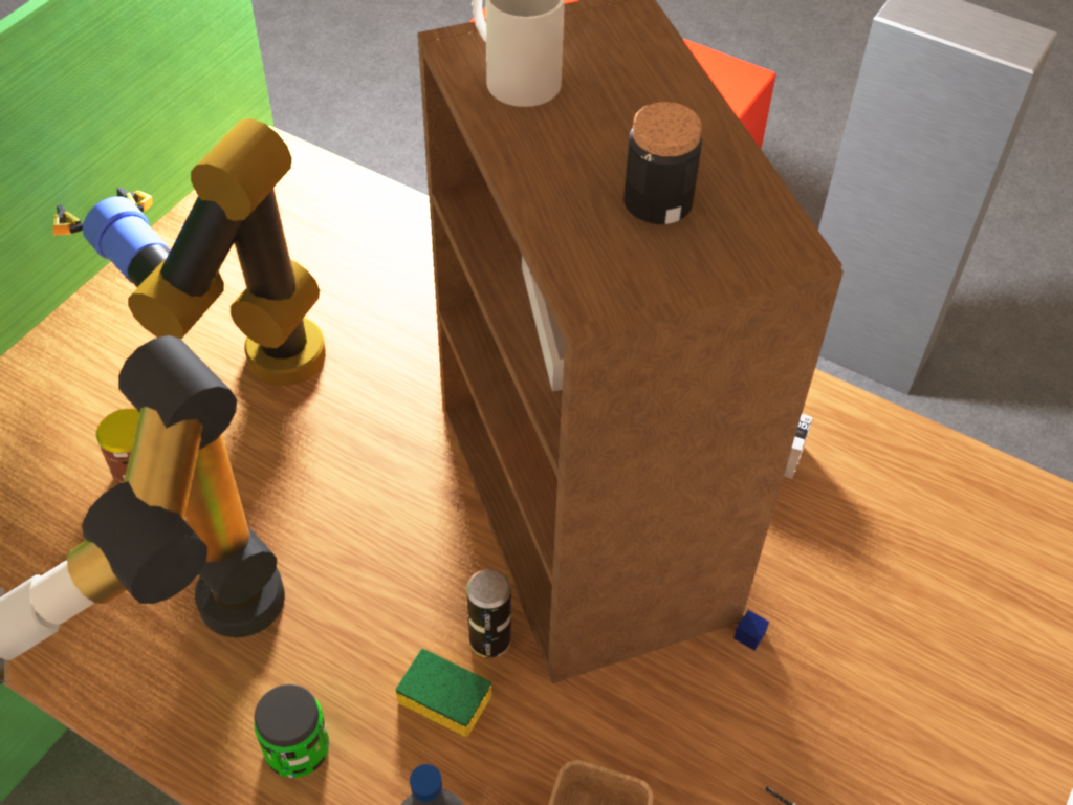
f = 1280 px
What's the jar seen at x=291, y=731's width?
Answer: Approximately 7 centimetres.
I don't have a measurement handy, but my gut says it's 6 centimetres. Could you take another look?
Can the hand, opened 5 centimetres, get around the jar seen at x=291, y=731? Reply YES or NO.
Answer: NO
